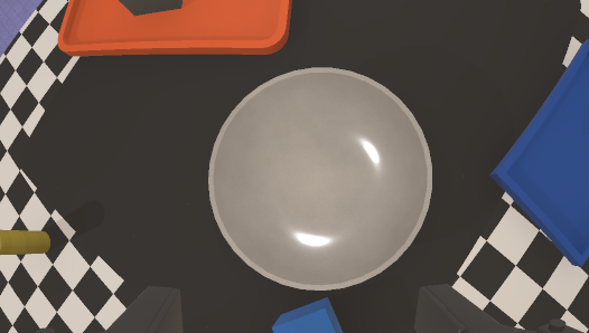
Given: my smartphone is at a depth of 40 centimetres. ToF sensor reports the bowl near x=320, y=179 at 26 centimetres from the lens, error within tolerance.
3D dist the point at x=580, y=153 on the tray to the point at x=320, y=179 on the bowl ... 20 centimetres
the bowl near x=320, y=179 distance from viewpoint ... 26 centimetres
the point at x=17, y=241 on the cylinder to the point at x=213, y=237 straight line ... 16 centimetres
